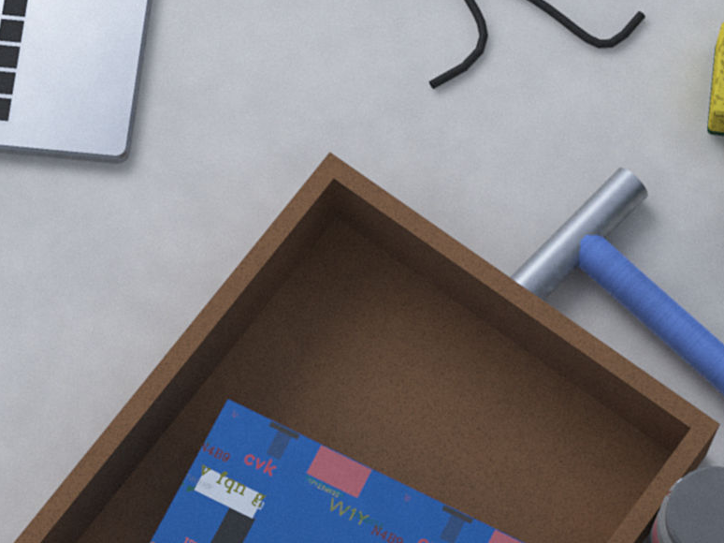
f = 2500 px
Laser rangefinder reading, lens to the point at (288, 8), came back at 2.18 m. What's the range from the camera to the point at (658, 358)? 2.07 m.
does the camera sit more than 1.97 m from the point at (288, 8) Yes.
